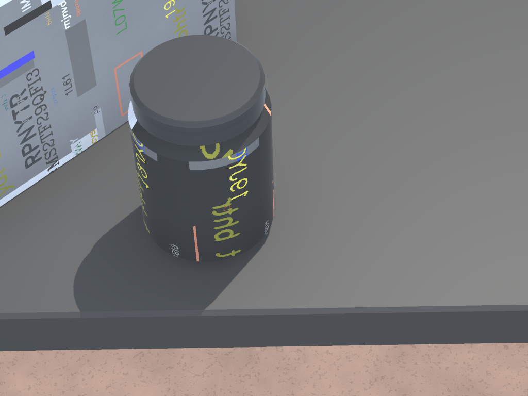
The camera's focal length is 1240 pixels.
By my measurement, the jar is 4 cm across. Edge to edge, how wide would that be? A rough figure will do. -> 4 cm
